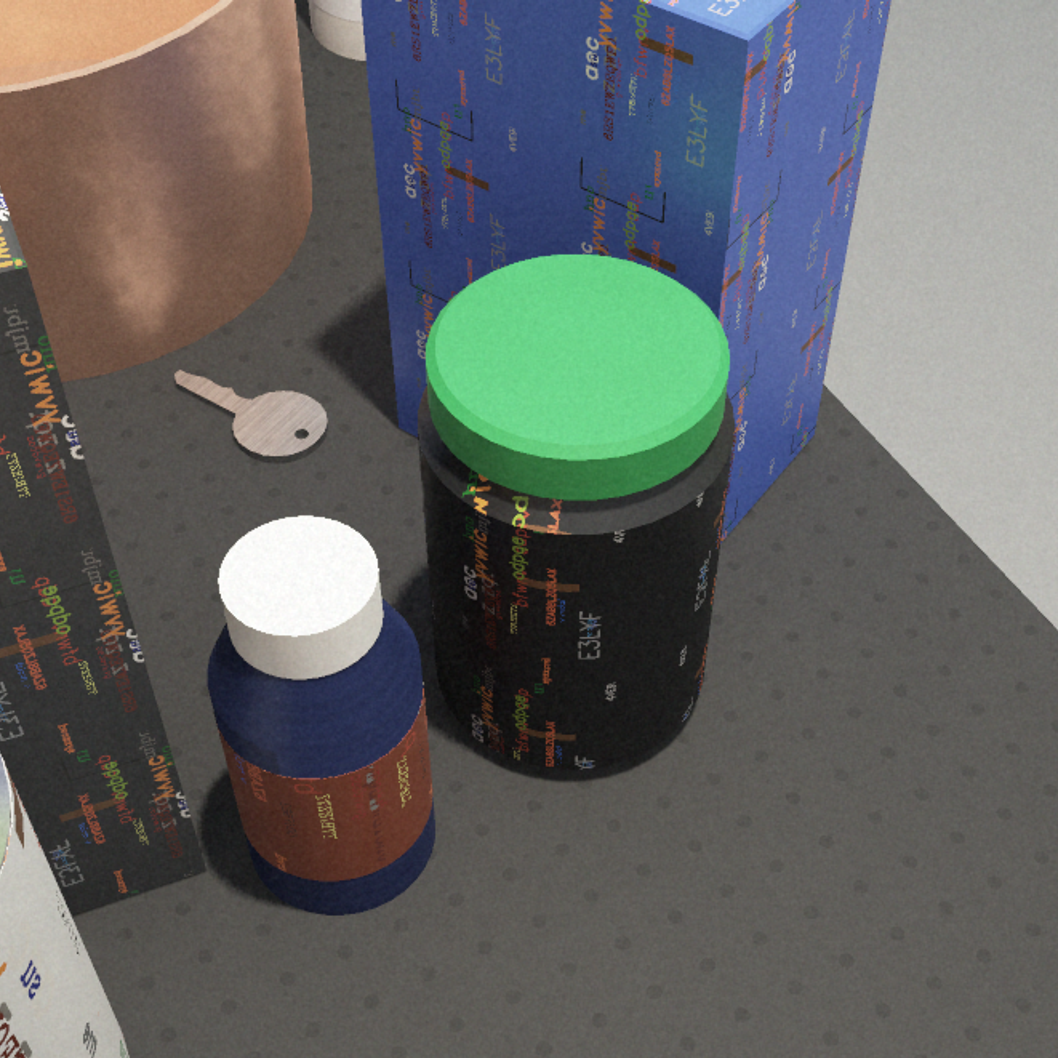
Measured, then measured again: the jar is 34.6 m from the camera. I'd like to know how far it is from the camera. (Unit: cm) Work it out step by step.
34.6 m can't be right, so I'll go by the picture.
Real span ~ 6.2 cm
Endpoints: (424, 511), (724, 511)
Apparent span = 724 - 424 = 300 px
Focal length ~ 1670 px
Distance from the camera = focal length * real span / apparent span = 1670 * 6.2 / 300 = 34.5 cm
